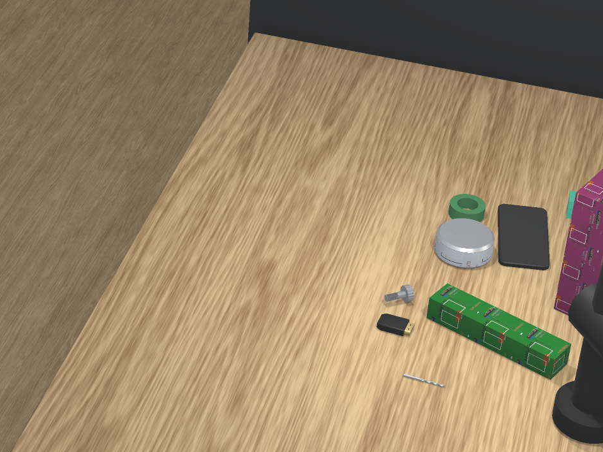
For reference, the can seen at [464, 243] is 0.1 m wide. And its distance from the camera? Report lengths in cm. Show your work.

True size = 10.0 cm (as stated)
Edge pixels: (435, 239), (492, 247)
Apparent size = √((492 − 435)² + (247 − 239)²) = 58 px
Focal length ≈ 1780 px
Distance from the camera = focal length × true size ÷ apparent size = 1780 × 10.0 ÷ 58 = 306.9 cm
